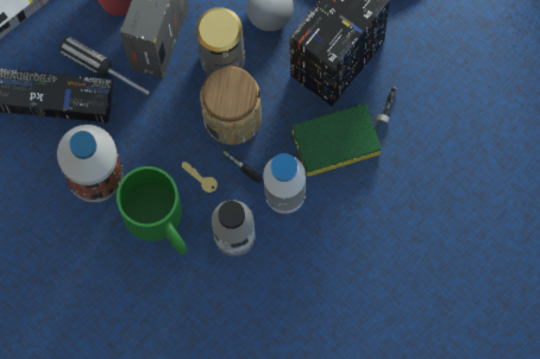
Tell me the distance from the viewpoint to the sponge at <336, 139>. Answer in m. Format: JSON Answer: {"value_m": 2.59}
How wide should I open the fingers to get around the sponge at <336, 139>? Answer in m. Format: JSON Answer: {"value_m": 0.06}
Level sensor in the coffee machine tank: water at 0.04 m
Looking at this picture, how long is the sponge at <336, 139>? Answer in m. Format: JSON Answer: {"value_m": 0.09}
